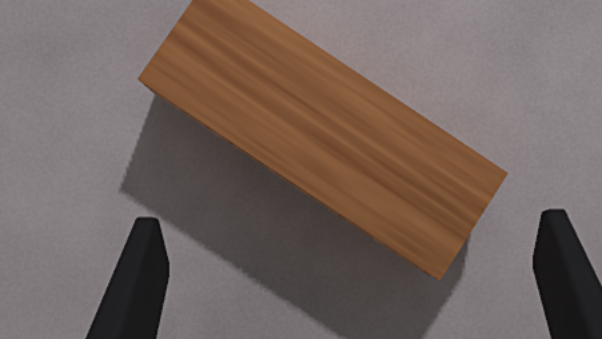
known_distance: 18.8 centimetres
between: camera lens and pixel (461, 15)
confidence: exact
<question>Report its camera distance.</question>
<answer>18.8 centimetres</answer>
